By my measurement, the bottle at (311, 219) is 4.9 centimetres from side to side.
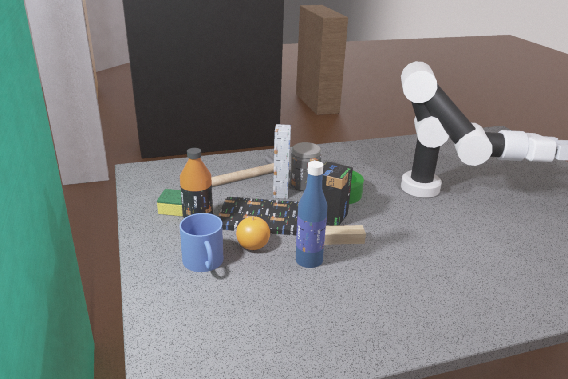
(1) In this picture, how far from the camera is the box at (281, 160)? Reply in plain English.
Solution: Relative to the camera, the box at (281, 160) sits at a depth of 106.2 centimetres.
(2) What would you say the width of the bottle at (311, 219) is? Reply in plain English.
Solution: The bottle at (311, 219) measures 4.9 centimetres across.
